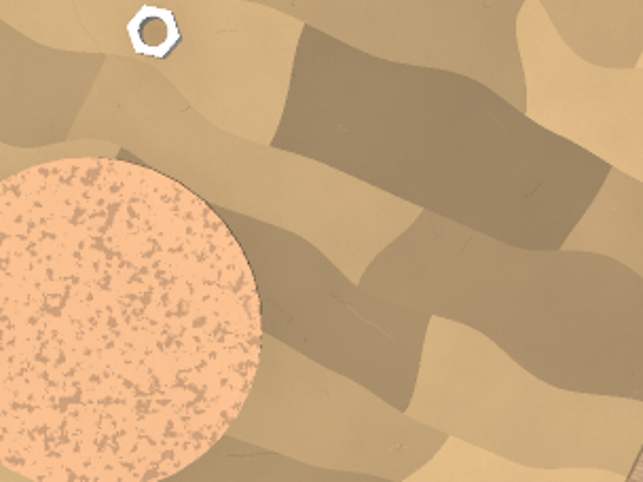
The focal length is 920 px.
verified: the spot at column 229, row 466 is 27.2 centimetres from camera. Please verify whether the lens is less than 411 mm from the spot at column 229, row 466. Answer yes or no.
Yes.

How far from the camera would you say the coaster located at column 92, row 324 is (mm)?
It's 263 mm away.

